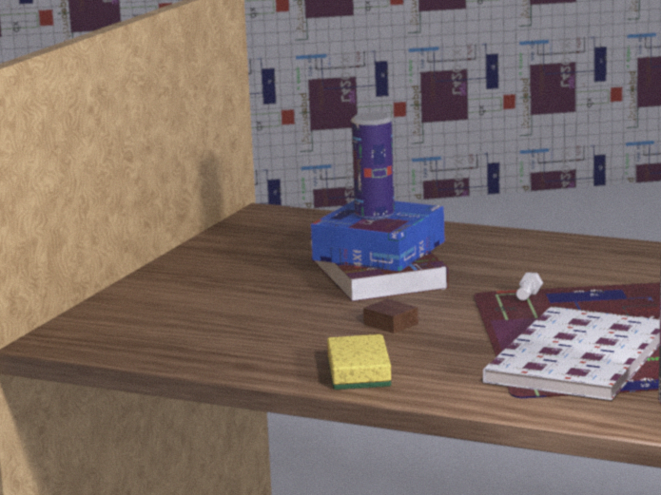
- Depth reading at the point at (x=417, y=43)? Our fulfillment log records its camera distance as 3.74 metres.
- 3.74 metres from the camera.
